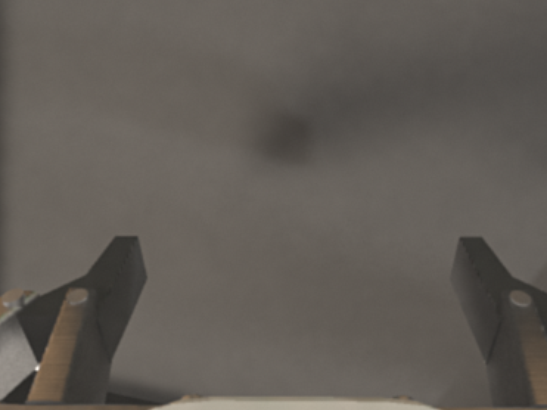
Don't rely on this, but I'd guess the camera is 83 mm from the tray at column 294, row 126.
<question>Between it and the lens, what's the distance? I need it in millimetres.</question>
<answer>154</answer>
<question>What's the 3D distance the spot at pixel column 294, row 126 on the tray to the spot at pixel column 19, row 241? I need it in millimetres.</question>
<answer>123</answer>
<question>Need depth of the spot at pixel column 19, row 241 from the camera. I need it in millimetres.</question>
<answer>189</answer>
